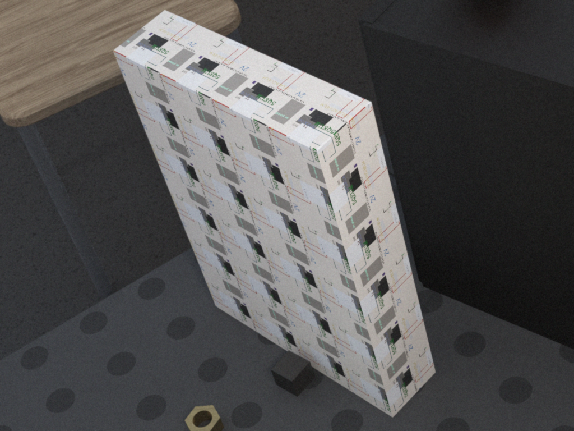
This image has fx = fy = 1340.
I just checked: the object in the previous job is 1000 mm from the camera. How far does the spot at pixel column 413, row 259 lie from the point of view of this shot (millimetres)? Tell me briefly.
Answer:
Roughly 1161 mm.
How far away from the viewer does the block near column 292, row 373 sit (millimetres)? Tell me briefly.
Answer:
Looks like 1073 mm.
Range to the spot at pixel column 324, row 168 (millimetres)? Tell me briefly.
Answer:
Depth: 861 mm.
